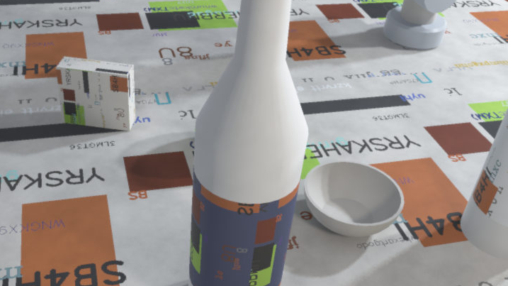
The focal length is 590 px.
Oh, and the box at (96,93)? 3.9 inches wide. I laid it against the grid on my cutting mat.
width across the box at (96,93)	3.9 inches
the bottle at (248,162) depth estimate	16.8 inches
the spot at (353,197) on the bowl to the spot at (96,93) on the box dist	14.1 inches
